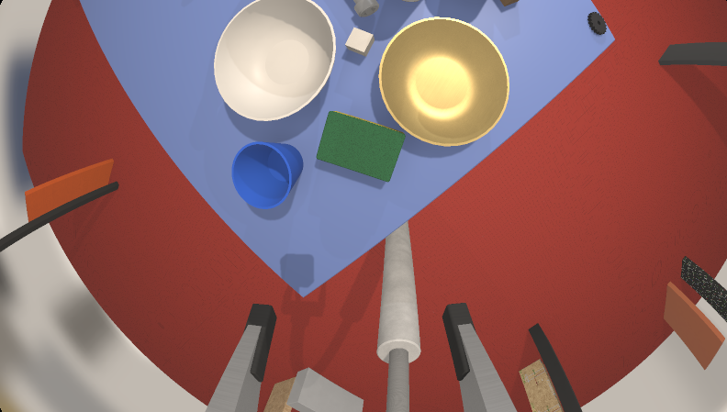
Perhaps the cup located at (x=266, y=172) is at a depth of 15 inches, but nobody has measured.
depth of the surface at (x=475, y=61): 11 inches
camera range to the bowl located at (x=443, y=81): 12 inches
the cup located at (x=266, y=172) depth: 14 inches
